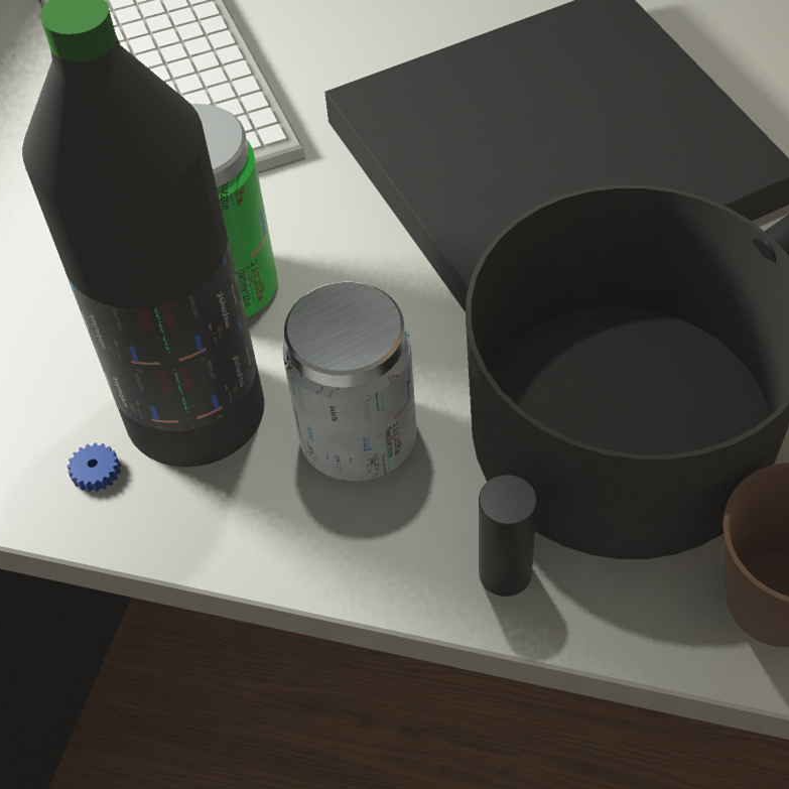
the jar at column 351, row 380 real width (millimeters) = 70
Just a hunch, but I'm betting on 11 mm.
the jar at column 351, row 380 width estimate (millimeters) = 70
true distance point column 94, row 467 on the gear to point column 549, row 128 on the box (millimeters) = 395
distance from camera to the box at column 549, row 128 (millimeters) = 968
